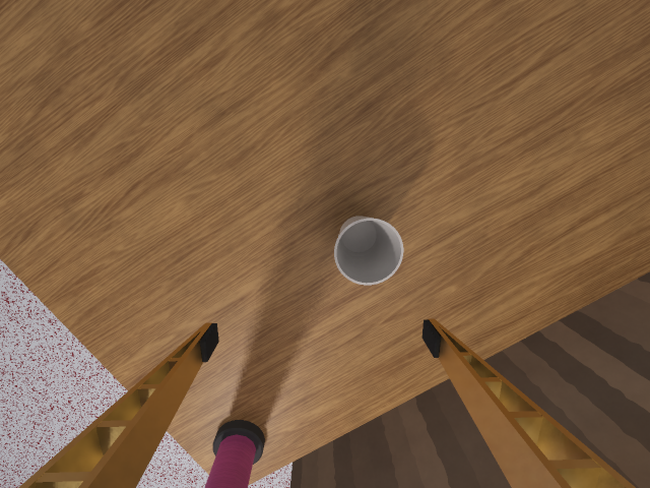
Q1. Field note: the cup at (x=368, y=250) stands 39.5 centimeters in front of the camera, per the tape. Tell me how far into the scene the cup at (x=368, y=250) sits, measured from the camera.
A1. 39.5 centimeters

